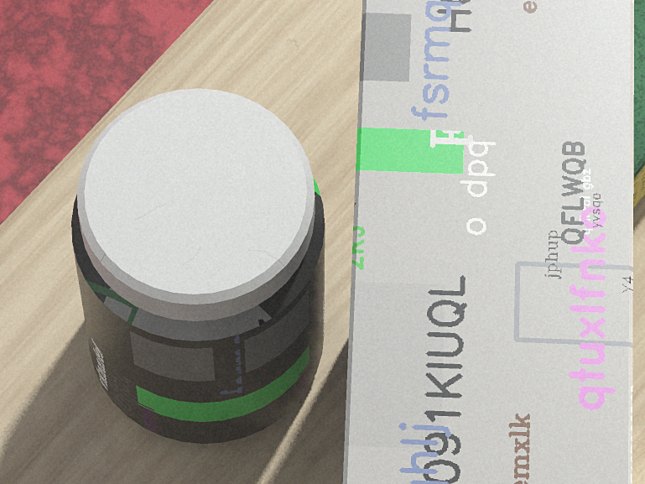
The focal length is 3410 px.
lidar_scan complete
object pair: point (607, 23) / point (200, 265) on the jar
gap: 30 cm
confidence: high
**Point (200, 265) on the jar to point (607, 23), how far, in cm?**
30 cm.

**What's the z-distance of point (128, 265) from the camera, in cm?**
110.4 cm.

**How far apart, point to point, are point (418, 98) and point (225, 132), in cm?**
30.6 cm.

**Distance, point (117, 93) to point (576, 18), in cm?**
131.4 cm.

